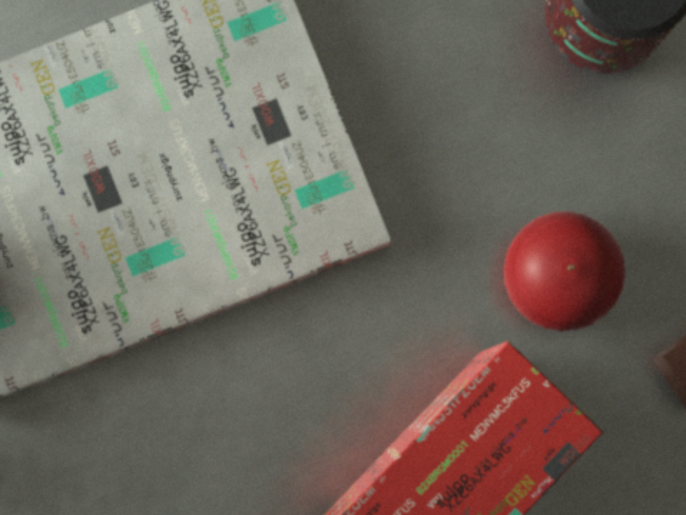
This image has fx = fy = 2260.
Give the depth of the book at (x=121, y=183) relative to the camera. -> Looks like 1.194m.
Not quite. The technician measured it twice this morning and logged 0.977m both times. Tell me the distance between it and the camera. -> That's given as 0.977m.
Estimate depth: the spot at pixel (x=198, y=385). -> 0.996m.
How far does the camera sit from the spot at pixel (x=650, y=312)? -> It's 0.998m away.
